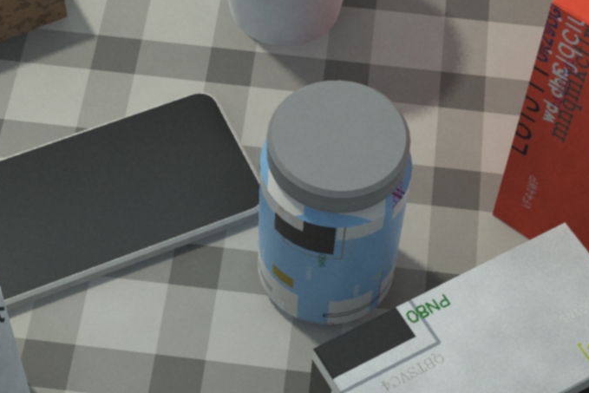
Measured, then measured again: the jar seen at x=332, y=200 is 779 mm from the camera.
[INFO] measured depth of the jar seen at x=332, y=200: 779 mm
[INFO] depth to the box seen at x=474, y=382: 769 mm
